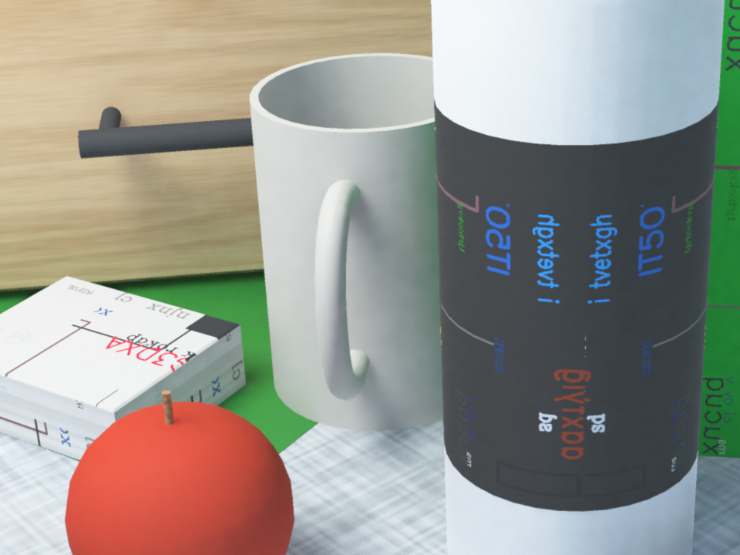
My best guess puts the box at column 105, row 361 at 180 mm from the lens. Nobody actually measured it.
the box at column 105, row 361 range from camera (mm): 542
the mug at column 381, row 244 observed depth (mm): 511
